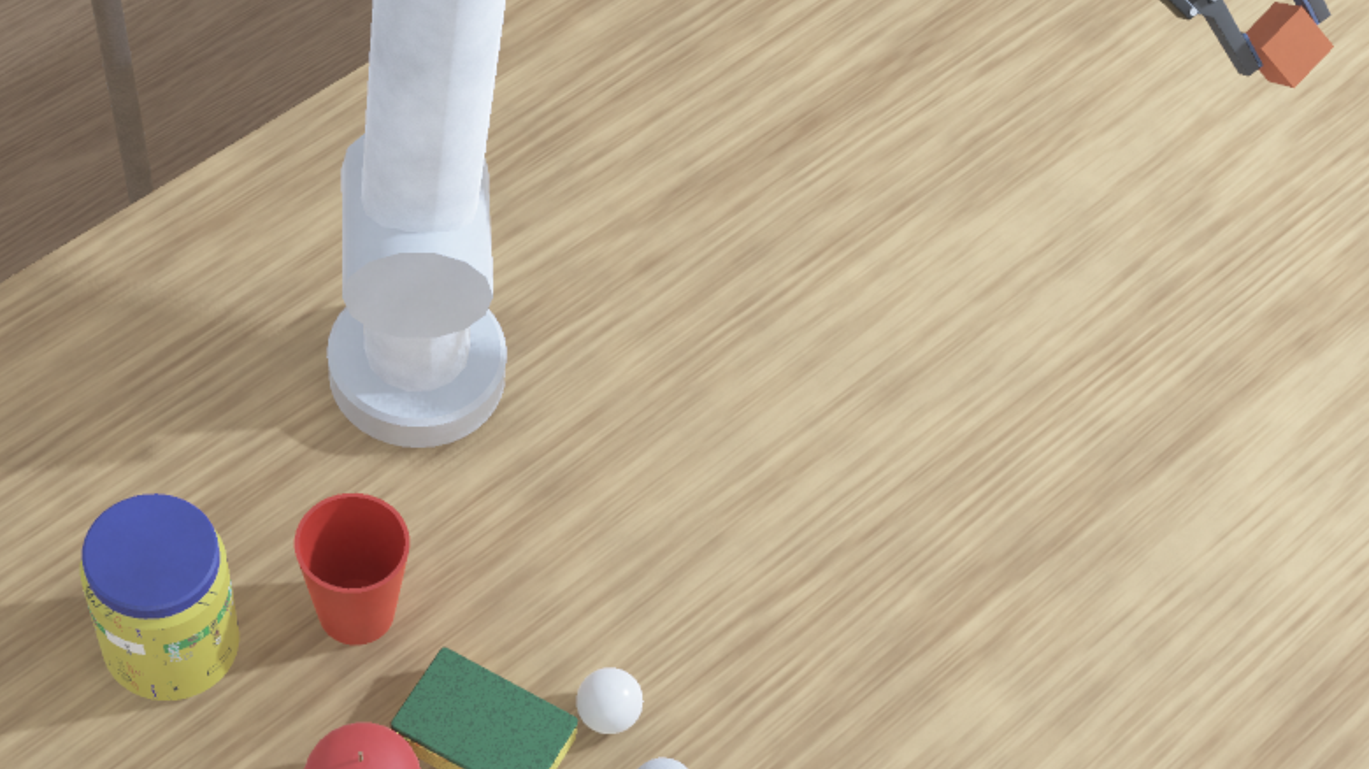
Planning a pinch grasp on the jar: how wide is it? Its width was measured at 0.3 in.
0.3 in can't be right. It looks like about 0.3 feet.

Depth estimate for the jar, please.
About 4.2 feet.

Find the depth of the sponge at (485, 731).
About 4.5 feet.

